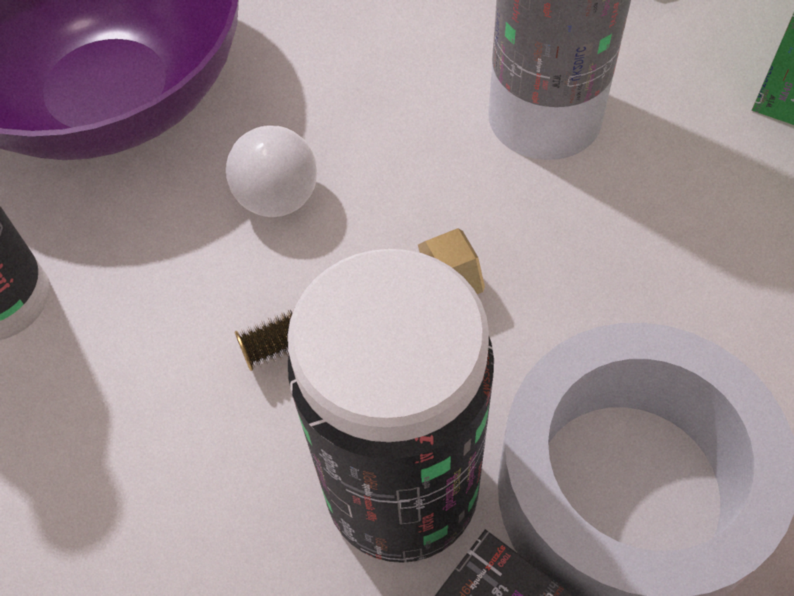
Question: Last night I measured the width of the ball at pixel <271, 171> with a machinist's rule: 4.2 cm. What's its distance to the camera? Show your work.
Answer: Physical span = 4.2 cm (as stated)
Endpoints: (226, 171), (316, 171)
Span in the image = 316 − 226 = 90 px
Focal length ≈ 950 px
Distance = focal length × physical span ÷ span in the image = 950 × 4.2 ÷ 90 = 44.3 cm
